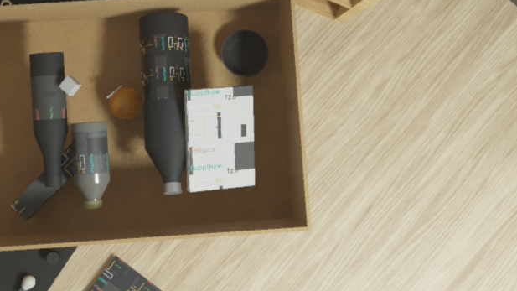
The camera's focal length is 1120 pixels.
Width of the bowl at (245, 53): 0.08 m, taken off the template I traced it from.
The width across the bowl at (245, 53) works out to 0.08 m.
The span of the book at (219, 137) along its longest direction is 0.16 m.
